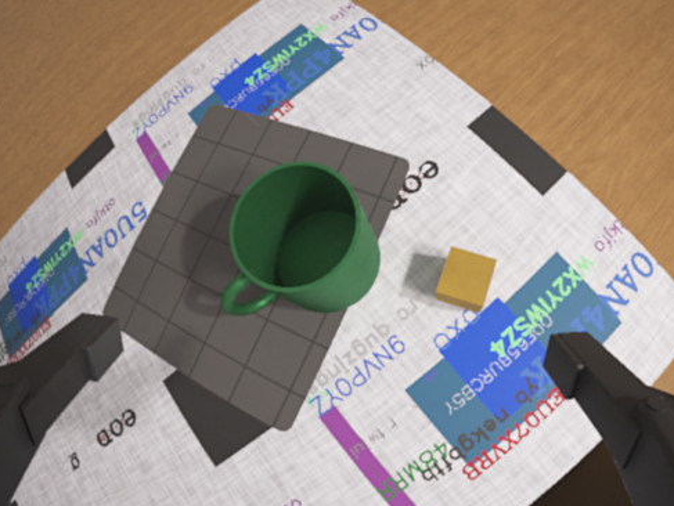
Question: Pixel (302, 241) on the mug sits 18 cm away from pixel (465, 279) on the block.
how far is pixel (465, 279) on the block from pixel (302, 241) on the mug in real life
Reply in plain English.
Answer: In the real scene, pixel (302, 241) on the mug and pixel (465, 279) on the block are separated by 18 cm, point to point.

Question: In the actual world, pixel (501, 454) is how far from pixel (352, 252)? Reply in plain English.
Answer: Between pixel (501, 454) and pixel (352, 252), the distance is 24.5 cm.

